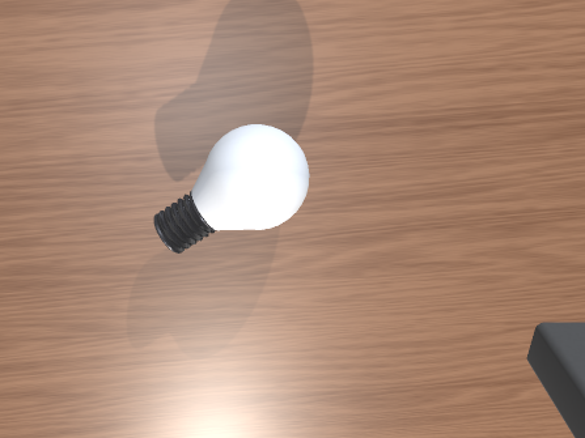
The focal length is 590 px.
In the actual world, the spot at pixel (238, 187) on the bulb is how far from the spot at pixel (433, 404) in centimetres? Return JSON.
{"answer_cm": 16.1}
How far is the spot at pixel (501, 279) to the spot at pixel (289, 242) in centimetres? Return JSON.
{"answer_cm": 9.1}
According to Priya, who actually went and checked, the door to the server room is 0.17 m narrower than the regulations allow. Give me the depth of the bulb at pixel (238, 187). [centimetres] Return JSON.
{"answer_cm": 18.4}
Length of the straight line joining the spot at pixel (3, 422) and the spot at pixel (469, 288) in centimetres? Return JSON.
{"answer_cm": 21.6}
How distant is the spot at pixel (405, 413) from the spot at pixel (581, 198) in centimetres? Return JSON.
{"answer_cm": 12.5}
